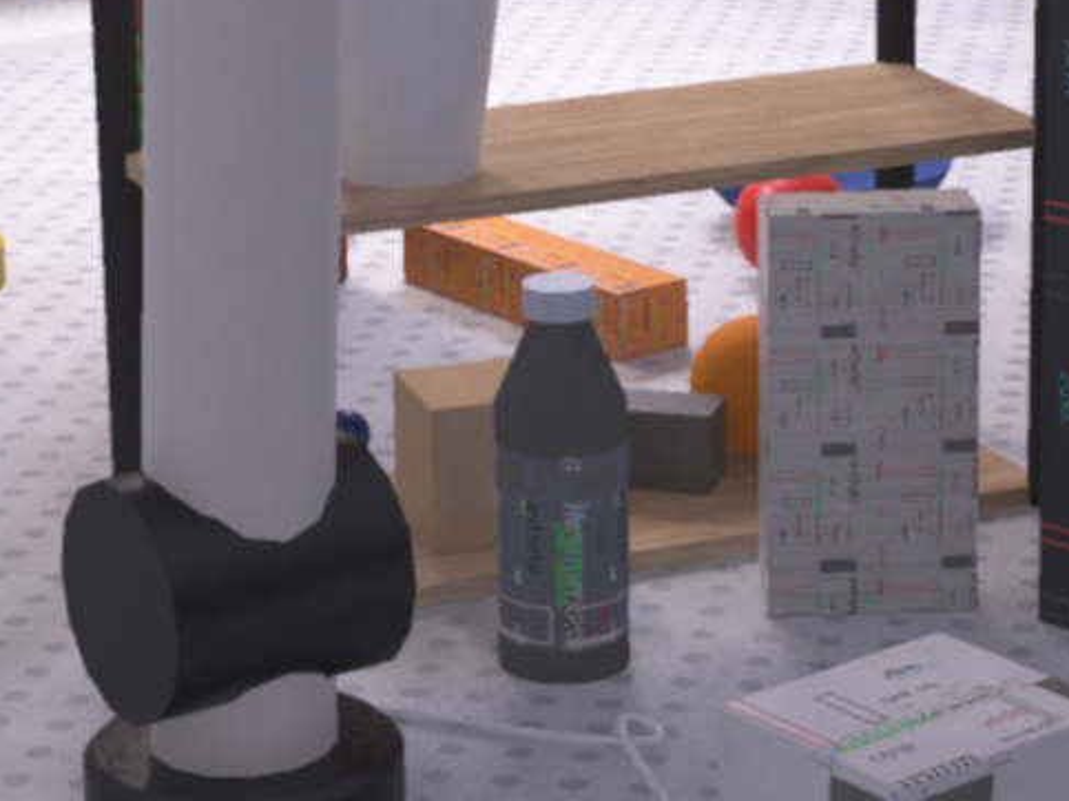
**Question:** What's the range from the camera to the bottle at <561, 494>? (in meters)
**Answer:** 1.53

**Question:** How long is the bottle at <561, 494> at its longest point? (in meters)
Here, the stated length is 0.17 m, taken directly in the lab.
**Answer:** 0.17

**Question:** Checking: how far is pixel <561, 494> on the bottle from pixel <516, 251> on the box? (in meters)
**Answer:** 0.53

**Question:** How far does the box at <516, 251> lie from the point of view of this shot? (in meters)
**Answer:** 2.05

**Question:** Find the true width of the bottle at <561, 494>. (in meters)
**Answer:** 0.05

